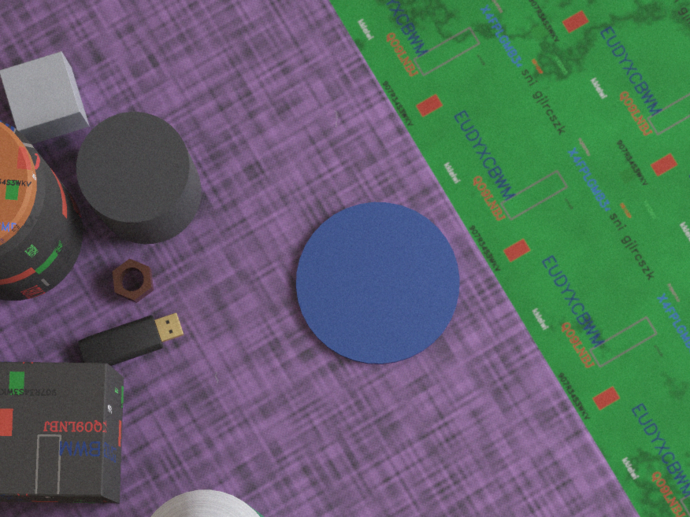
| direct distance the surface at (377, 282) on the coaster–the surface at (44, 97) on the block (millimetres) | 197 |
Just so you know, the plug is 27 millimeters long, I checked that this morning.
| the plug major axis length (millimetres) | 27 |
